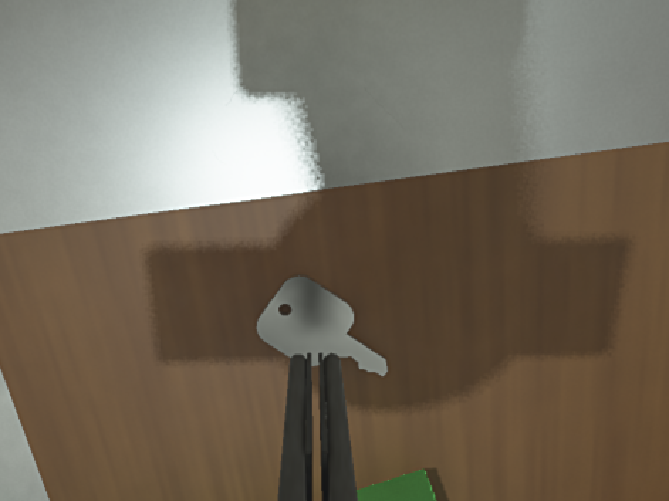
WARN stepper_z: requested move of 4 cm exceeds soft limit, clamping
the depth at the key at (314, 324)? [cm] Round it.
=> 14
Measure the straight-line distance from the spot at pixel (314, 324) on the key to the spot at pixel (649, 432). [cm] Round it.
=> 12
